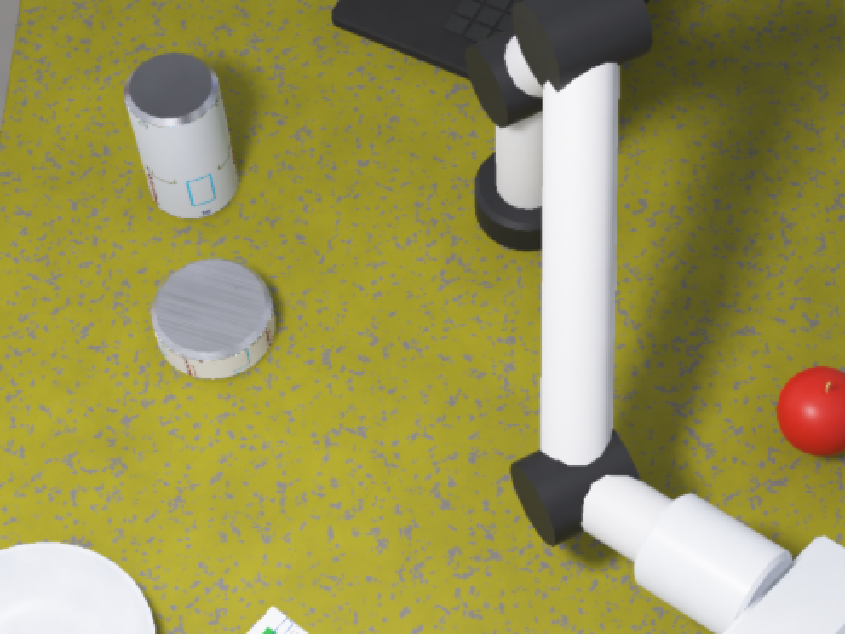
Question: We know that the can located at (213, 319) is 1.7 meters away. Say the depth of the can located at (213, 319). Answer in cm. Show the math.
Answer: Distance from the camera ≈ 170.0 cm (from the question)
Answer: 170.0 cm
